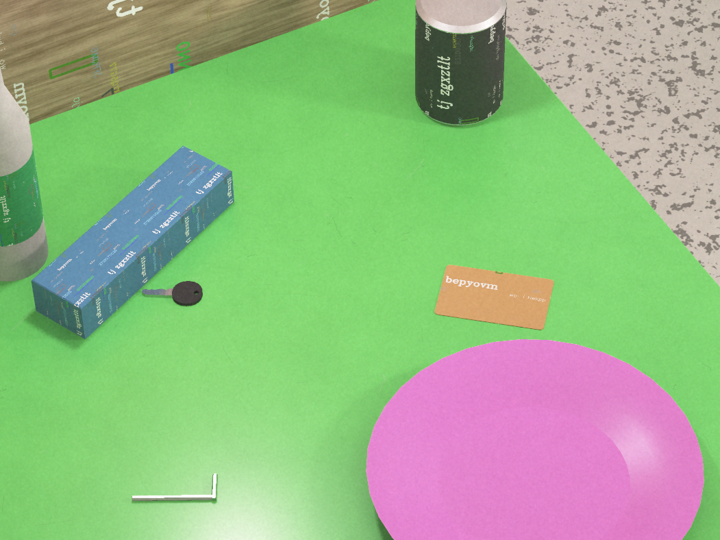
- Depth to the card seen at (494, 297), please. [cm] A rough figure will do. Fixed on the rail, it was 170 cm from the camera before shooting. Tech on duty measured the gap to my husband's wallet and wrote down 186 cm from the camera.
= 170
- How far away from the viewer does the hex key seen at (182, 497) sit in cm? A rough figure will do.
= 158
